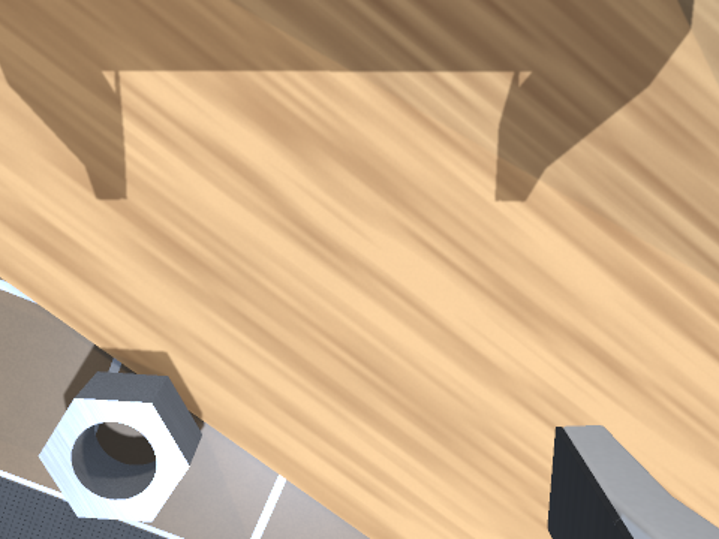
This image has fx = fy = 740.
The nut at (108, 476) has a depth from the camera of 18.8 centimetres.
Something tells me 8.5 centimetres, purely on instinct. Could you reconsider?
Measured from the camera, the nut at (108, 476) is 18.8 centimetres away.
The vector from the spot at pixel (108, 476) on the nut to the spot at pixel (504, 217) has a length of 12 centimetres.
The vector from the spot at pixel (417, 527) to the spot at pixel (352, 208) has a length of 9 centimetres.
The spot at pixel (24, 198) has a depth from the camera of 17.9 centimetres.
